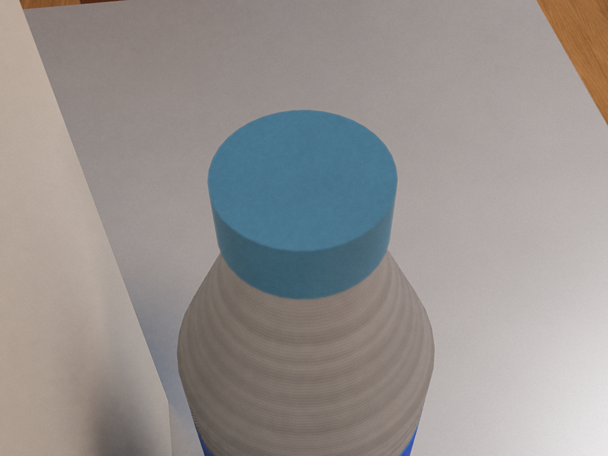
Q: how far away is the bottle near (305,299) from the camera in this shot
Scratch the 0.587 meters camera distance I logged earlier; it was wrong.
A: 0.115 meters
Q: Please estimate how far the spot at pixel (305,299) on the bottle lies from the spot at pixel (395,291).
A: 0.026 meters
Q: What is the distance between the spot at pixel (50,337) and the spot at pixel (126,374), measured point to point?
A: 0.073 meters
